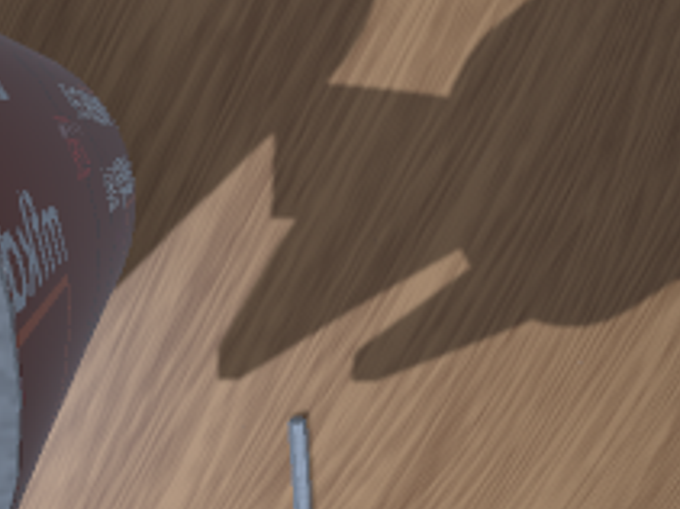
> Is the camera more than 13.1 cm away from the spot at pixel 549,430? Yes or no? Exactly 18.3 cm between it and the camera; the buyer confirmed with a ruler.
yes
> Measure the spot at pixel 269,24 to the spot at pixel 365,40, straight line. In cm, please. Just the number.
2.3
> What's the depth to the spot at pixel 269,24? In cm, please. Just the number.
14.6
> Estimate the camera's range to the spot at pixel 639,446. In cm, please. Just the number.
19.3
